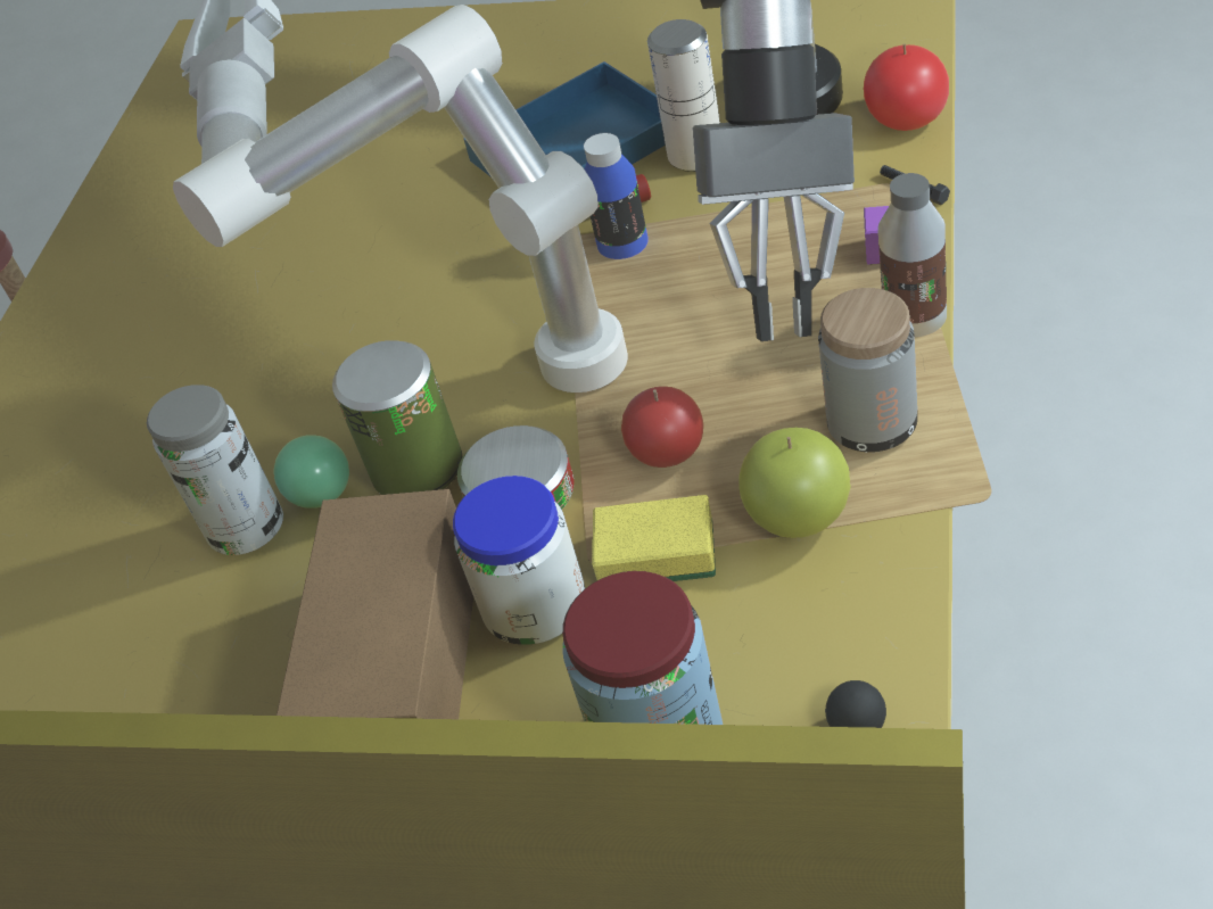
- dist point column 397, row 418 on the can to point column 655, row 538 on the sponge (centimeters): 21.1
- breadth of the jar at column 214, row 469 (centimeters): 5.9
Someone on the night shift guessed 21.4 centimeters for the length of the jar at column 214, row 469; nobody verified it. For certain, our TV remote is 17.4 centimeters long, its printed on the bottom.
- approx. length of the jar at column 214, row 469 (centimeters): 13.8
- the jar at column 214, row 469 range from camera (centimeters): 114.4
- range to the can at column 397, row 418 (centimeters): 116.3
